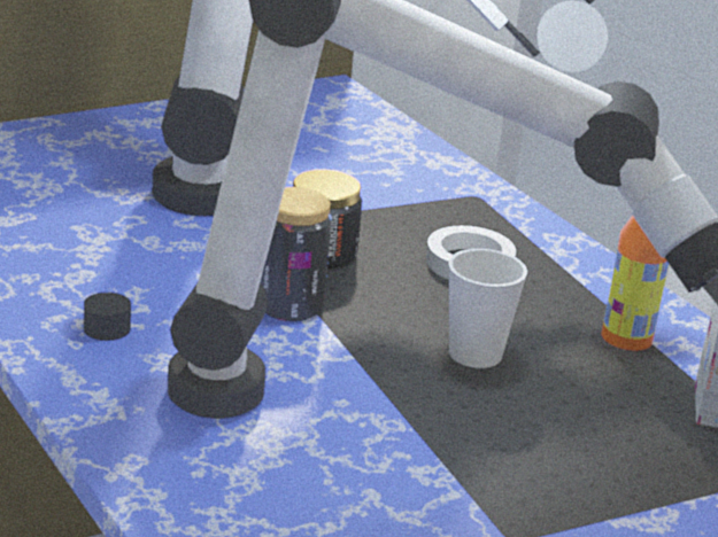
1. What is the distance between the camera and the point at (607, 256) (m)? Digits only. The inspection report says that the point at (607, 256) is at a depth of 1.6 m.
1.6
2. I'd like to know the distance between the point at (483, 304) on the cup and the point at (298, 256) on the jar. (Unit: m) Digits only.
0.18
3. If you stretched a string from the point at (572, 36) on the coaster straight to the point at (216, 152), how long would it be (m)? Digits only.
0.39
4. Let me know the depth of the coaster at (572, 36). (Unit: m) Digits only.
1.55
